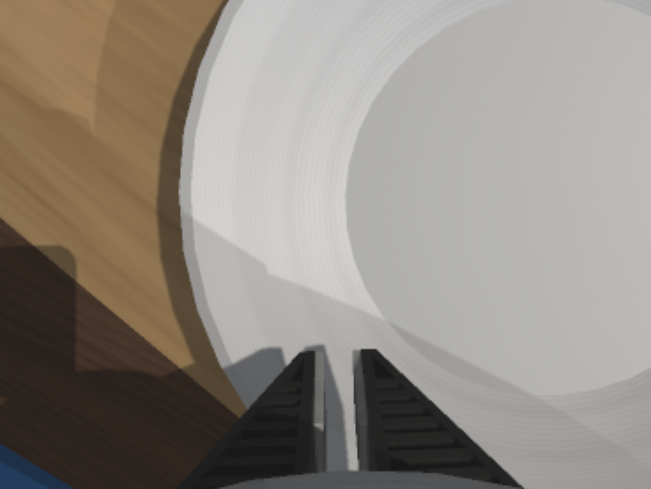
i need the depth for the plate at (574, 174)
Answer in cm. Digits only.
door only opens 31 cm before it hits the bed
15.9
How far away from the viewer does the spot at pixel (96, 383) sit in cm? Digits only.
20.2
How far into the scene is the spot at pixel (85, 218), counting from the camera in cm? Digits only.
19.9
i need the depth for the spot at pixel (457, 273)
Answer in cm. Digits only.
16.7
